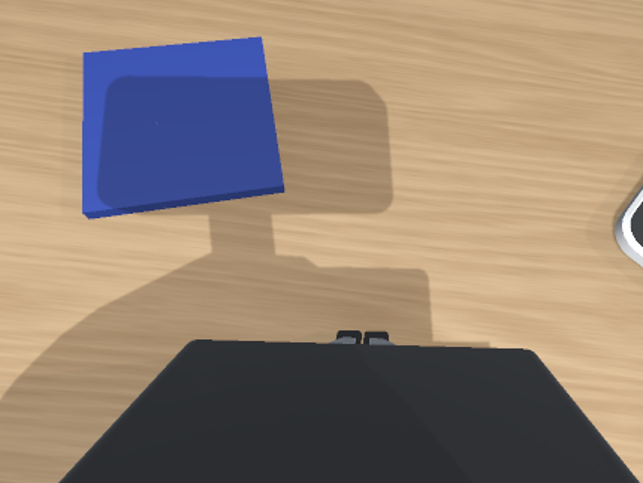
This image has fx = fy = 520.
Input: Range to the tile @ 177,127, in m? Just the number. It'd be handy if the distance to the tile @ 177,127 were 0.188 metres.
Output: 0.187
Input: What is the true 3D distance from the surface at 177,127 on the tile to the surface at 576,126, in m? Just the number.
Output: 0.151
